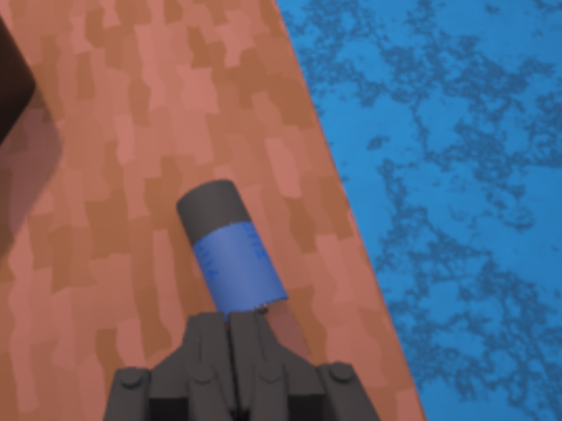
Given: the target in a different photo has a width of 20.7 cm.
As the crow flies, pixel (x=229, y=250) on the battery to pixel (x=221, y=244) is 0.4 cm.
